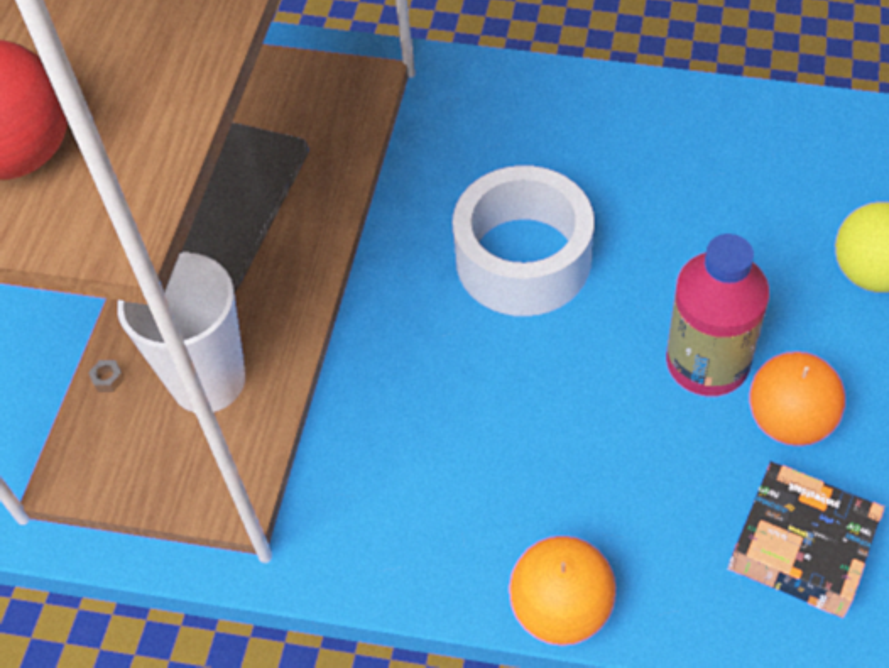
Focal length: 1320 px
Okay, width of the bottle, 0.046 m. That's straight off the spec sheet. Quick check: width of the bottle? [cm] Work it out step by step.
Physical span ≈ 4.6 cm, as given
There's nothing to calculate: the width is 4.6 cm.
